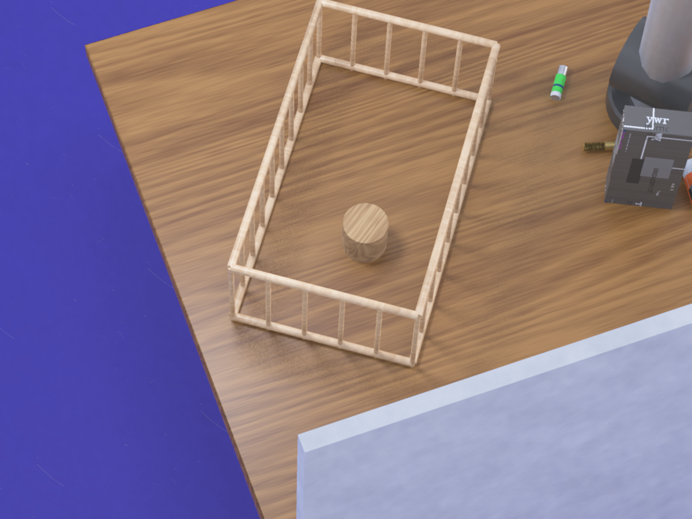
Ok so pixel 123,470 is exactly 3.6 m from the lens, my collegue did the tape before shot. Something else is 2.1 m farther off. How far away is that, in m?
5.7 m
